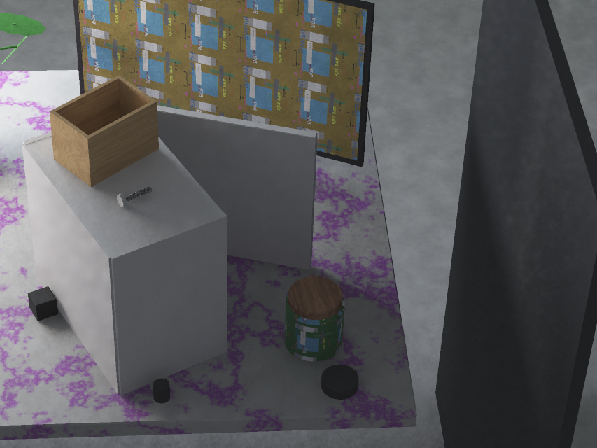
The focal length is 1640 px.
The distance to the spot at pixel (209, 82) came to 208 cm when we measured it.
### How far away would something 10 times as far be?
2080 cm

